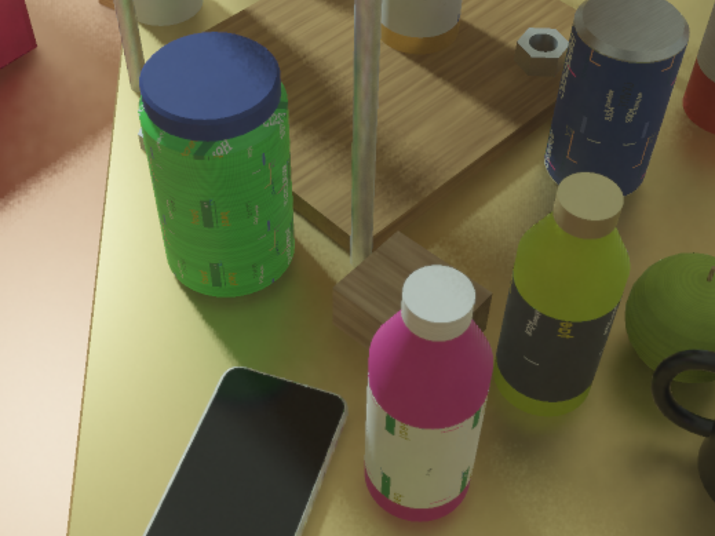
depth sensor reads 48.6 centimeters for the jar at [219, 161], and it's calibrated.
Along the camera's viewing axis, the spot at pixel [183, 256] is 54.9 centimeters out.
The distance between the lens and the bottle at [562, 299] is 45.5 centimeters.
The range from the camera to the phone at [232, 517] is 48.2 centimeters.
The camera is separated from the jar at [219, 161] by 48.6 centimeters.
